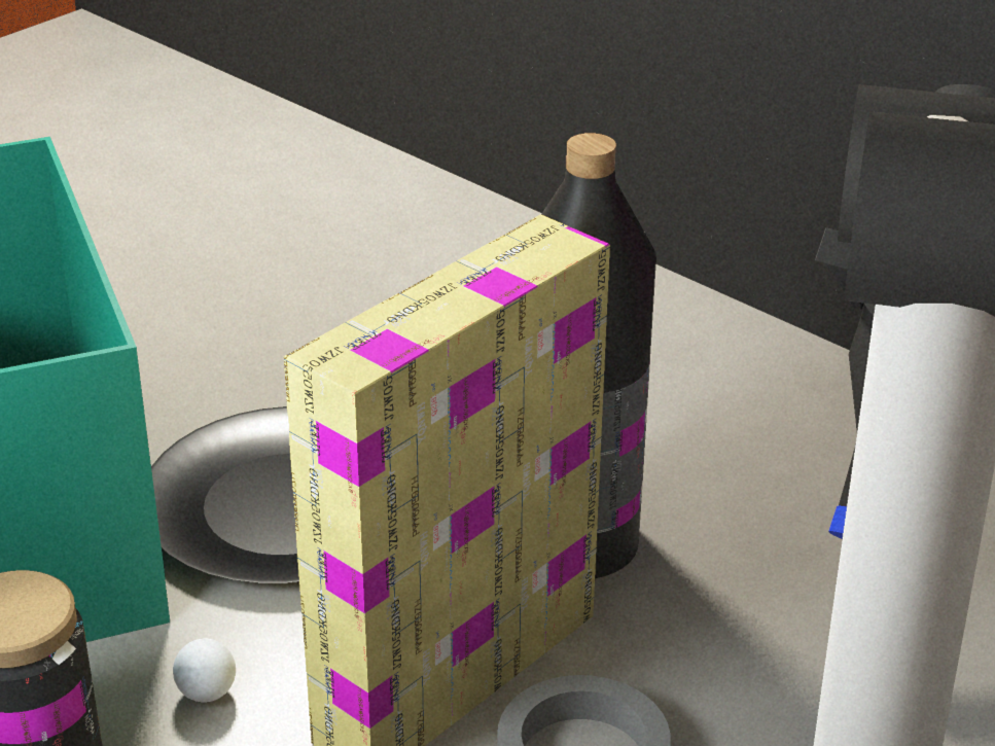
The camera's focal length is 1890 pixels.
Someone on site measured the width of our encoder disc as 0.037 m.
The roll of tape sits 1.182 m from the camera.
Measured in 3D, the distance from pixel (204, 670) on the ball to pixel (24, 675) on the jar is 0.149 m.
